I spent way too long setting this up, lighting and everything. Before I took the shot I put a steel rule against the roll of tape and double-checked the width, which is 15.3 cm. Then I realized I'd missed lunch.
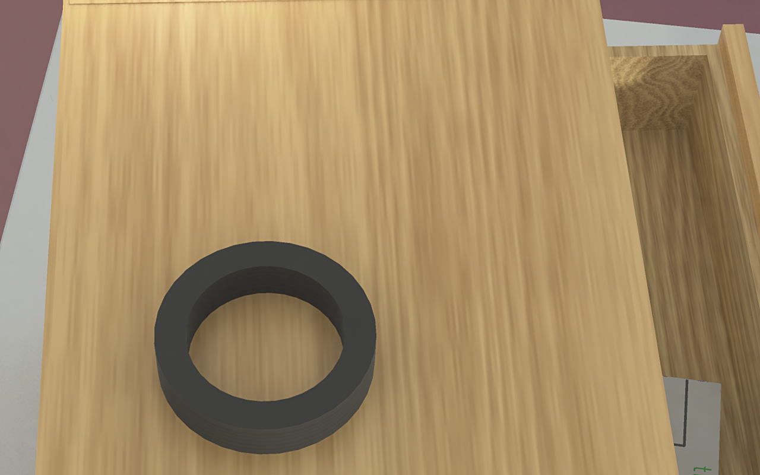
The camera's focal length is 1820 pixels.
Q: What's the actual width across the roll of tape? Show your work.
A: True size = 15.3 cm (your figure)
There's nothing to calculate: the width is 15.3 cm.
